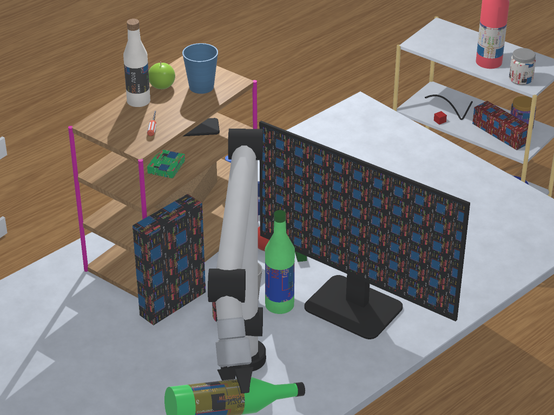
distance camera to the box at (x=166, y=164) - 3.48 m
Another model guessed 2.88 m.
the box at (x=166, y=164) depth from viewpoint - 3.48 m
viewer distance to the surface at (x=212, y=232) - 3.78 m
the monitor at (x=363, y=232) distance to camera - 3.37 m
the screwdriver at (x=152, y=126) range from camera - 3.35 m
